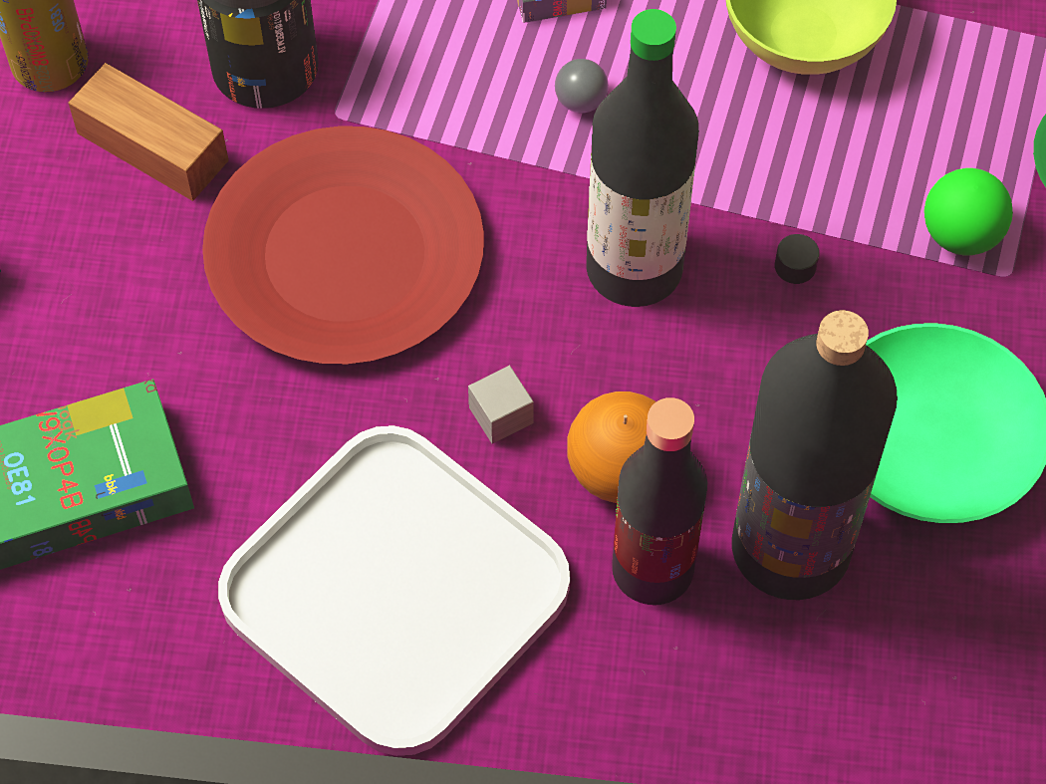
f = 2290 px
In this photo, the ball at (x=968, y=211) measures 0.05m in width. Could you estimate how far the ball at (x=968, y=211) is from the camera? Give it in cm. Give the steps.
Actual span = 5.0 cm (your figure)
Endpoints: (924, 211), (1012, 211)
Span in the image = 1012 - 924 = 88 px
Depth = focal length * actual span / span in the image = 2290 * 5.0 / 88 = 130.1 cm
